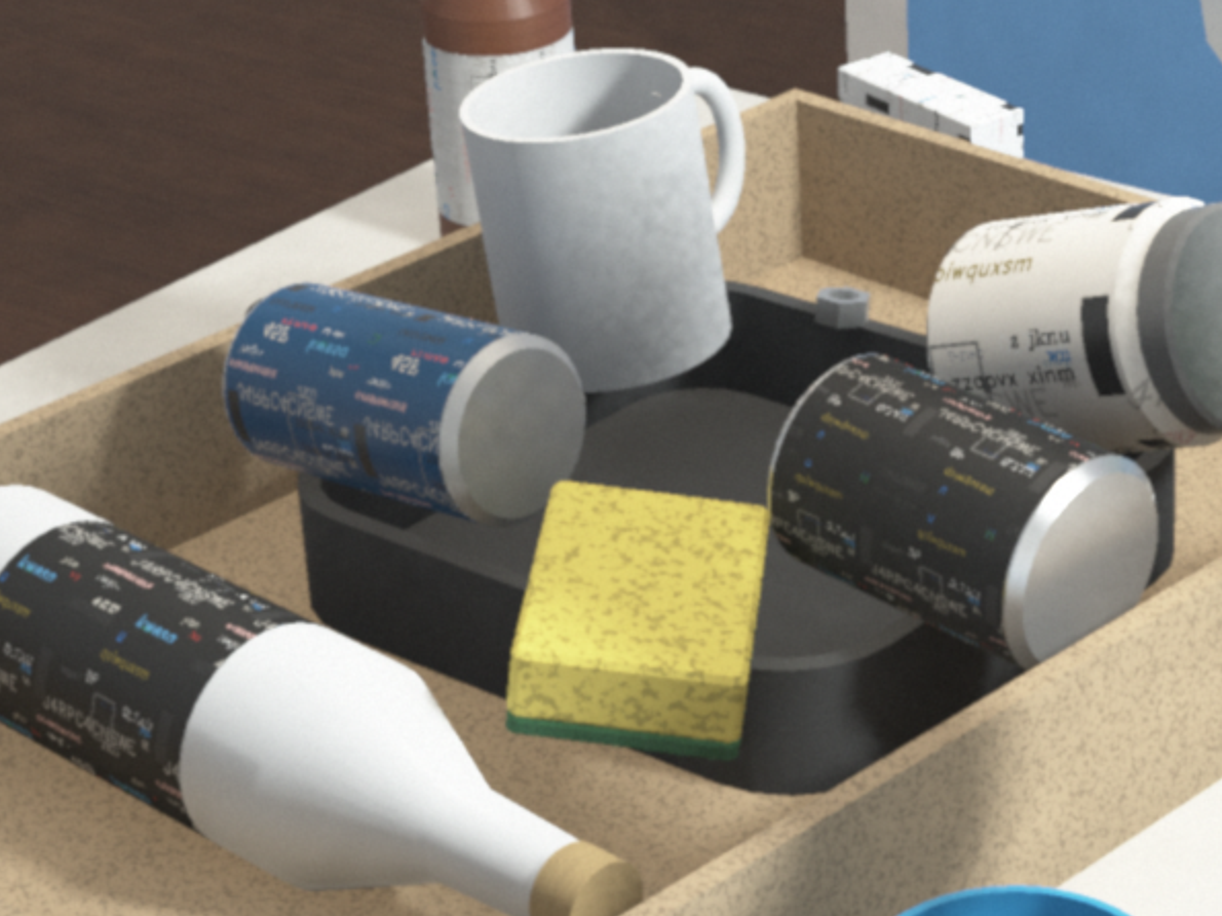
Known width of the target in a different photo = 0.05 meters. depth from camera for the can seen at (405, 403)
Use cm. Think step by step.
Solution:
Real size ≈ 6.4 cm
Endpoints: (377, 494), (429, 311)
Apparent size = √((429 - 377)² + (494 - 311)²) = 190 px
Focal length ≈ 3760 px
Depth = focal length · real size / apparent size = 3760 · 6.4 / 190 = 126.7 cm
